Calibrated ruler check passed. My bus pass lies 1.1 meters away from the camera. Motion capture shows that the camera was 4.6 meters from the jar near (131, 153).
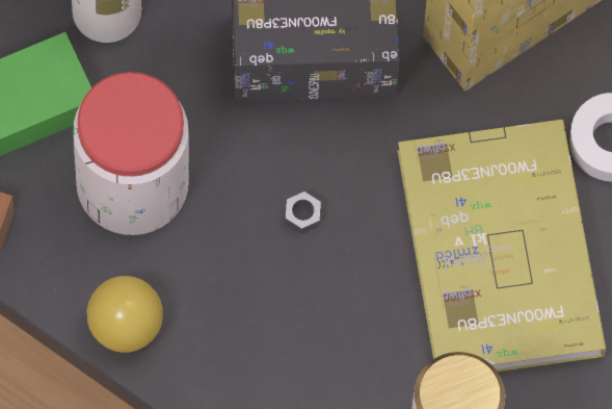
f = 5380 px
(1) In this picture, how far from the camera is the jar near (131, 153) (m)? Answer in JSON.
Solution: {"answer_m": 4.6}
